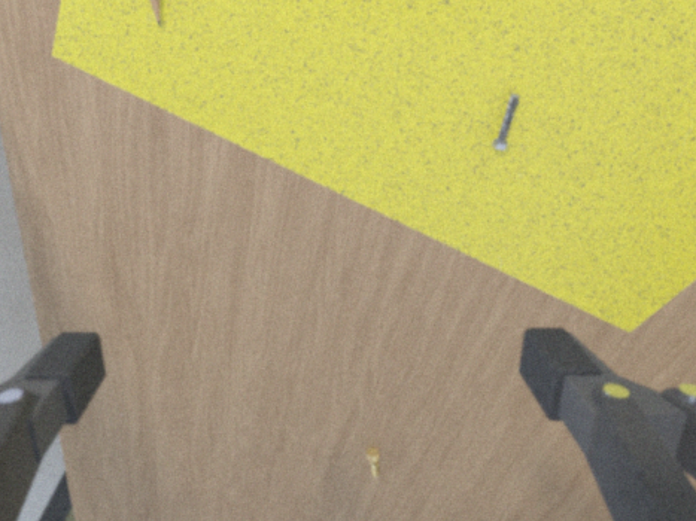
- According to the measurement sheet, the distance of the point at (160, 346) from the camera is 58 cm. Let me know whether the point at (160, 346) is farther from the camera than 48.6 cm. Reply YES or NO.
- YES
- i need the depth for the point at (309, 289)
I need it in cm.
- 51.6 cm
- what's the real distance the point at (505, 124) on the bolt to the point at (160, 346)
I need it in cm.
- 39.9 cm
